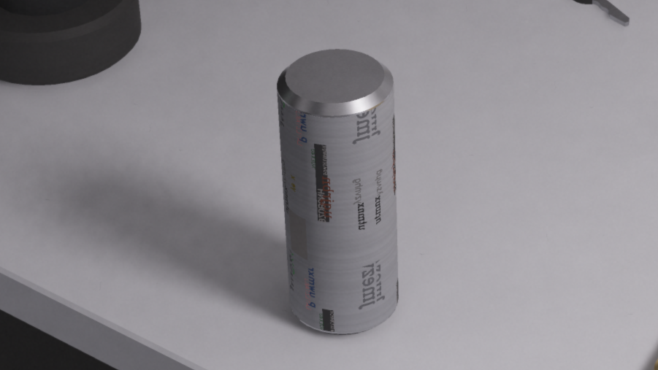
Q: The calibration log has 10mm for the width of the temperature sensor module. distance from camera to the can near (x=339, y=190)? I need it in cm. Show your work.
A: True size: about 5.2 cm
Edge pixels: (283, 195), (396, 188)
Apparent size = sqrt((396 - 283)^2 + (195 - 188)^2) = 113 px
Focal length: about 2150 px
Depth = focal length * true size / apparent size = 2150 * 5.2 / 113 = 98.9 cm
